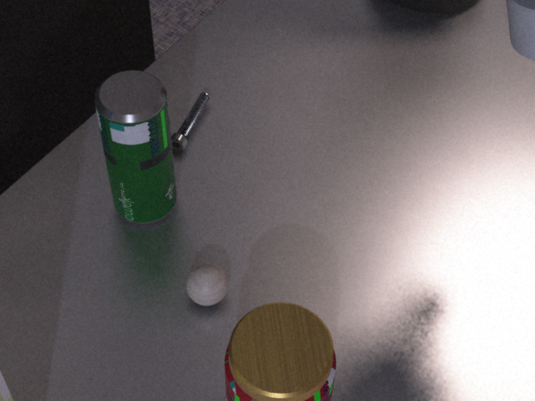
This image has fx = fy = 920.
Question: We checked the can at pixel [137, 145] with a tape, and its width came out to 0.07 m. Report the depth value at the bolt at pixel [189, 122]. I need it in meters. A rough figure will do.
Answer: 1.12 m.

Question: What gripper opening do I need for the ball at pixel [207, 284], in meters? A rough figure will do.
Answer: 0.04 m.

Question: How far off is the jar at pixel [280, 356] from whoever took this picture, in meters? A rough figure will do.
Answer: 0.79 m.

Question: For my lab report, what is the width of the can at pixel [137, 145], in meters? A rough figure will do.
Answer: 0.07 m.

